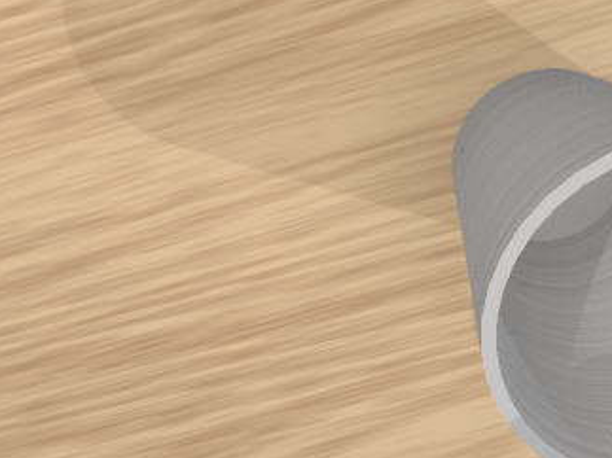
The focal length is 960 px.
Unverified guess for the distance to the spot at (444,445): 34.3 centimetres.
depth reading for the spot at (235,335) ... 30.3 centimetres
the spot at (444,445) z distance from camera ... 32 centimetres
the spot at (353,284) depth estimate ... 29.7 centimetres
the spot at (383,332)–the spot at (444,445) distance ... 4.8 centimetres
